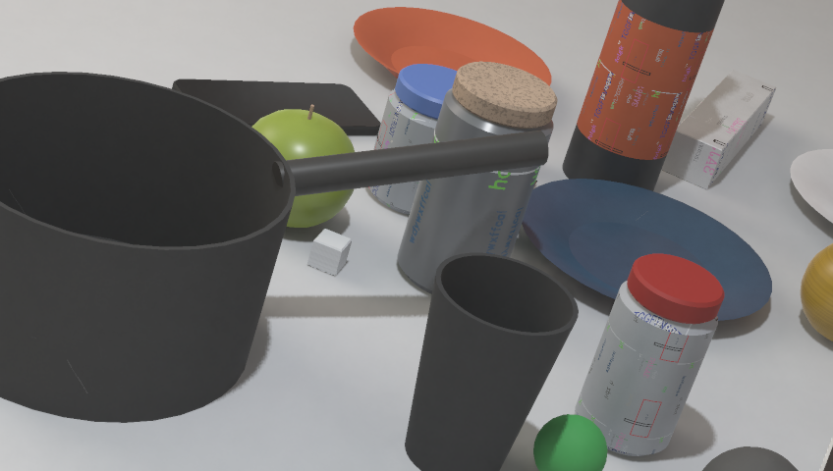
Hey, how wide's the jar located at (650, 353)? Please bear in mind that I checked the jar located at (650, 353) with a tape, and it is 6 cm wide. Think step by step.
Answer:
Real span ≈ 6.0 cm (given)
Answer: 6.0 cm
